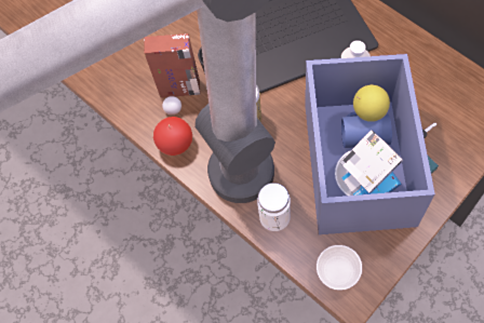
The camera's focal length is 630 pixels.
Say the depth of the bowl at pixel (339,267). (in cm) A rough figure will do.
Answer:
121 cm
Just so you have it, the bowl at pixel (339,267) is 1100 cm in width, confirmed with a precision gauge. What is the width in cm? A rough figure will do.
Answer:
I think there's been a mix-up: it looks like 8 cm, not 1100 cm.
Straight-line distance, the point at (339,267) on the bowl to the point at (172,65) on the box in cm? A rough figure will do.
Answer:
53 cm
